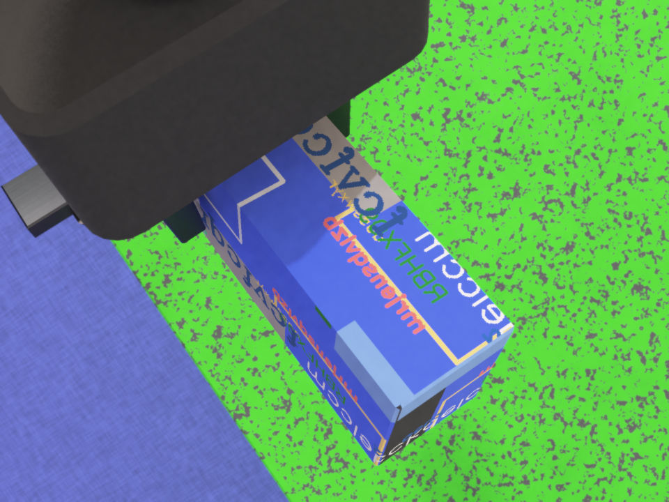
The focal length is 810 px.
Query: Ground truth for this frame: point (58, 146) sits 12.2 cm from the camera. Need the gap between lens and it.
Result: 12.2 cm
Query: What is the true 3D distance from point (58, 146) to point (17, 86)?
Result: around 1 cm
